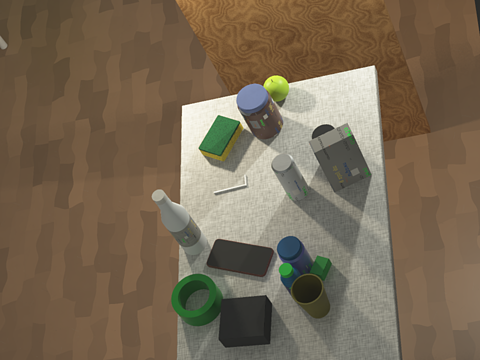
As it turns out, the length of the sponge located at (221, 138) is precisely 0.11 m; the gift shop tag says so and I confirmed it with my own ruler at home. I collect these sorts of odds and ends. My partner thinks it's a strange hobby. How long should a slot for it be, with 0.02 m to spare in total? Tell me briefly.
That comes to 0.13 m.
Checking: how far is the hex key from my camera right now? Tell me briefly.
2.9 m.
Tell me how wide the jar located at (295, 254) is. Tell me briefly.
0.06 m
